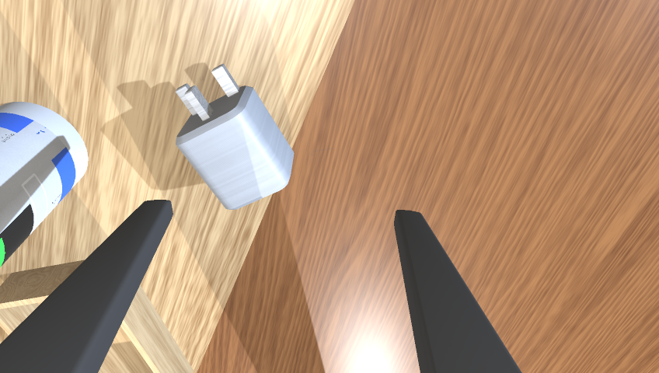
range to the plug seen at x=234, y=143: 20.9 cm.
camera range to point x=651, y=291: 31.5 cm.
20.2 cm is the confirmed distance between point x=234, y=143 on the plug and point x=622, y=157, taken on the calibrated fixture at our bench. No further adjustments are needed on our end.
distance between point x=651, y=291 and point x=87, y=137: 35.3 cm.
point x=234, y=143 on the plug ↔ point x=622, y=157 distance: 20.2 cm.
